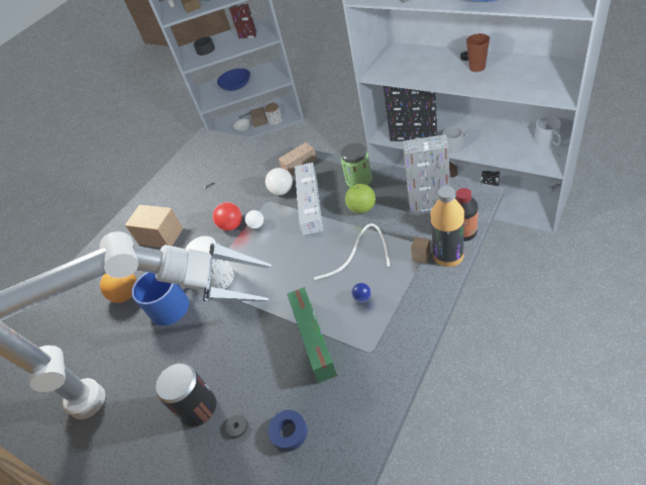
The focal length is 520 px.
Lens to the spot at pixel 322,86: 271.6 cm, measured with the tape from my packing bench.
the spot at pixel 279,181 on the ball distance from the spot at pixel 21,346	54.7 cm
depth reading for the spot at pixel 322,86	271.6 cm
